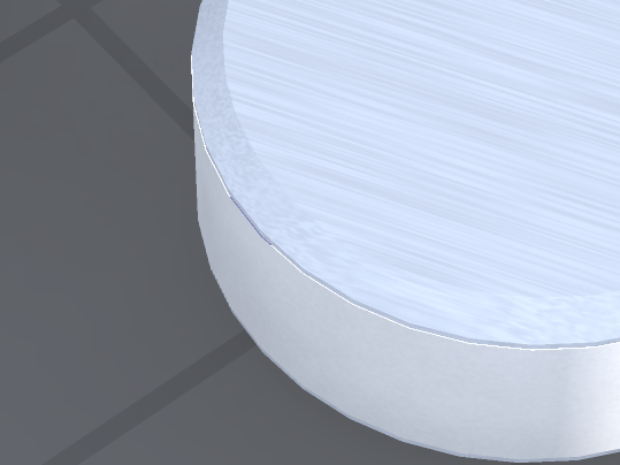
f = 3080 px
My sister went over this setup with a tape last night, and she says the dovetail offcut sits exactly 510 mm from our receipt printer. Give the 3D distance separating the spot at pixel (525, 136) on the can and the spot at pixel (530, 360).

They're about 29 mm apart.

